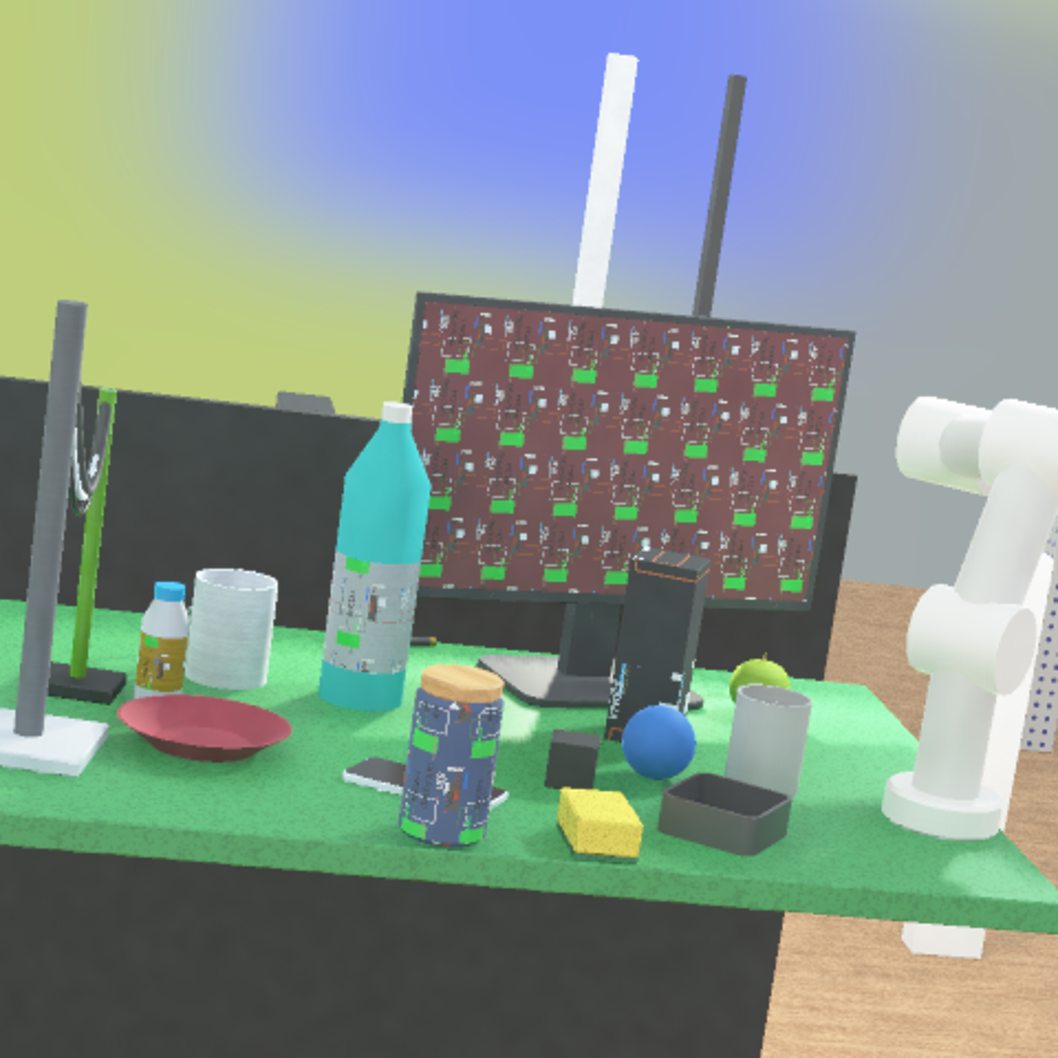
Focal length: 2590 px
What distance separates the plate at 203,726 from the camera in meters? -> The camera is 2.5m from the plate at 203,726.
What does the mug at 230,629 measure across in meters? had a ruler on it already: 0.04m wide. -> 0.04m wide.
